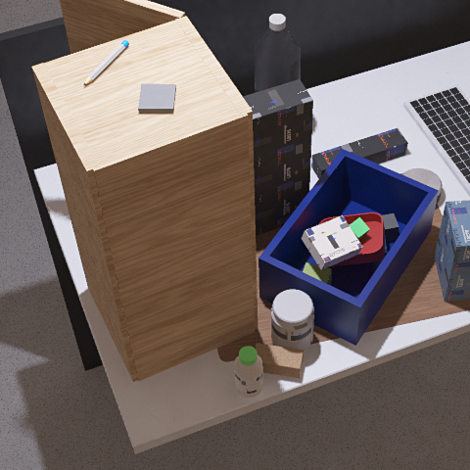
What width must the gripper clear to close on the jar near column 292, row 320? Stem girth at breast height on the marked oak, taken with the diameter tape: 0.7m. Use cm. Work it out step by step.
Depth ≈ 173.5 cm
Endpoints: (271, 320), (313, 320)
Size in the image = 313 - 271 = 42 px
Focal length ≈ 1020 px
Physical size = depth · size in the image / focal length = 173.5 · 42 / 1020 = 7.1 cm
